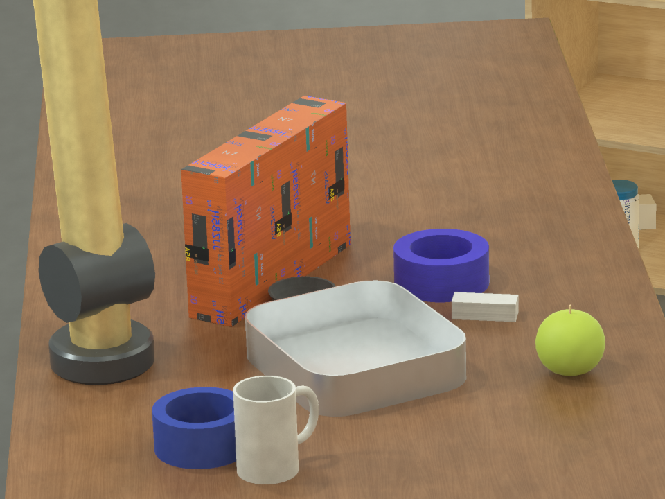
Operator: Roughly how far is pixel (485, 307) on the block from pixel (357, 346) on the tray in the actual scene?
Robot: 0.5 feet
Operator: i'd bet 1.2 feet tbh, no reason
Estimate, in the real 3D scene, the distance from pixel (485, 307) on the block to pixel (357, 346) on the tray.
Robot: 0.5 feet
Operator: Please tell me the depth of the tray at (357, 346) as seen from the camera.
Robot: 11.7 feet
